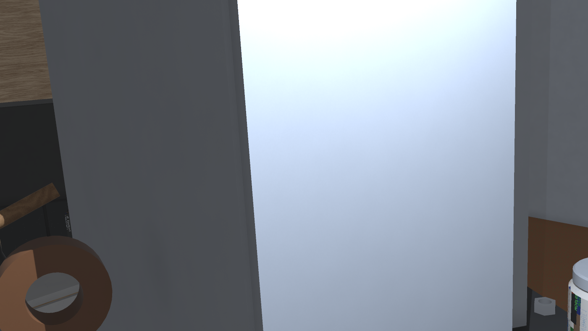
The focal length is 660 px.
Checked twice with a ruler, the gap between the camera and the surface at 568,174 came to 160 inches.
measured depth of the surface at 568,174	160 inches
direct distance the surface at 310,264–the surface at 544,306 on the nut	29.4 inches
